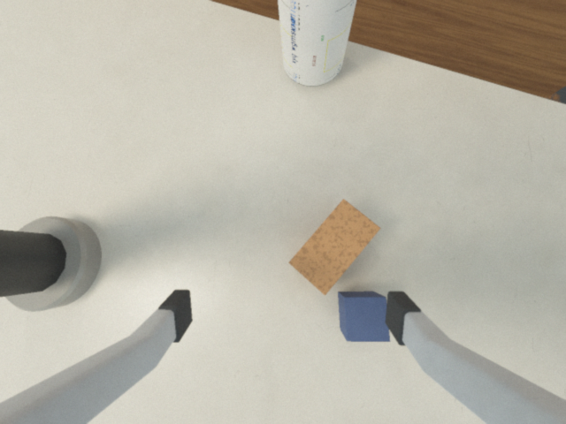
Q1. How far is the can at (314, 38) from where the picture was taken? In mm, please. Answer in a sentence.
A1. Along the camera's viewing axis, the can at (314, 38) is 200 mm out.

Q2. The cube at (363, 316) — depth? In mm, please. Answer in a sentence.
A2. Relative to the camera, the cube at (363, 316) sits at a depth of 182 mm.

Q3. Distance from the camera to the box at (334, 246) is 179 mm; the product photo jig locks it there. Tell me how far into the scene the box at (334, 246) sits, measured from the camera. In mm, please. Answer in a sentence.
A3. Relative to the camera, the box at (334, 246) sits at a depth of 179 mm.

